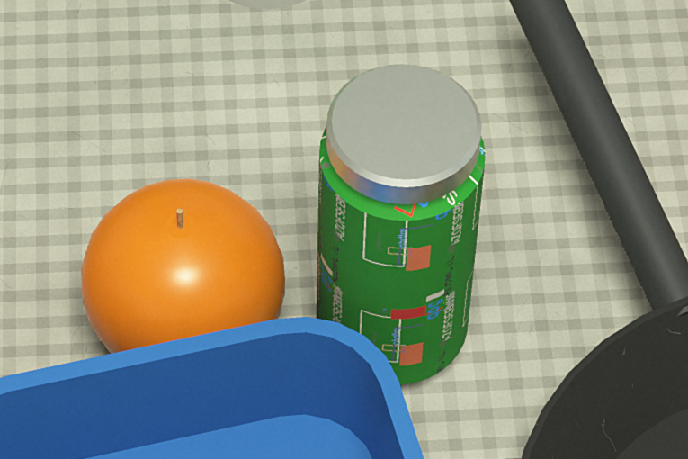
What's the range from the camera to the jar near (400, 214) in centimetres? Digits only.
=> 100.2
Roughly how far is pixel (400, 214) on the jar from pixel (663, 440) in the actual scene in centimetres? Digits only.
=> 16.7
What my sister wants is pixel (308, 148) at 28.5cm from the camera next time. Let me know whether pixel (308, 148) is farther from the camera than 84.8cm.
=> Yes
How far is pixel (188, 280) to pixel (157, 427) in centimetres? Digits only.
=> 6.7
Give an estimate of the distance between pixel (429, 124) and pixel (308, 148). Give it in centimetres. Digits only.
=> 17.9
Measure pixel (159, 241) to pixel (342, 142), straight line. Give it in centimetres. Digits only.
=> 9.8
